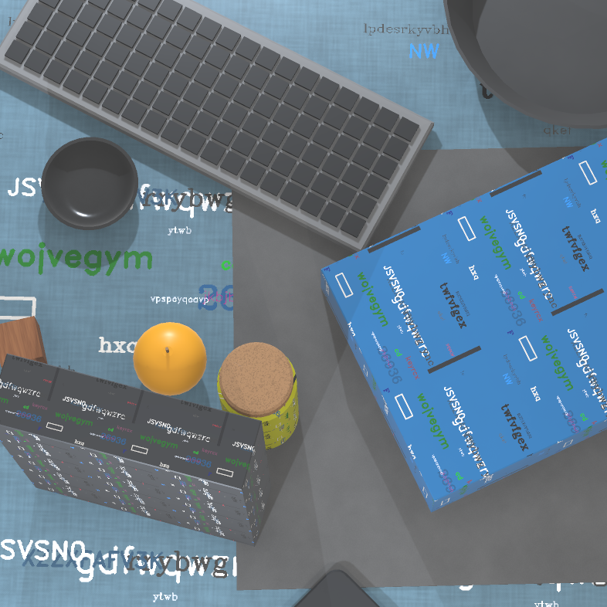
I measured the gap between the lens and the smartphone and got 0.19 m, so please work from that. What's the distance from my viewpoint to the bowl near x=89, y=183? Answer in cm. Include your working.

Physical size: about 8.1 cm
Opposite edges: (41, 183), (137, 183)
Size in pixels = 137 - 41 = 96 px
Focal length: about 2260 px
Depth = focal length * physical size / size in pixels = 2260 * 8.1 / 96 = 190.7 cm
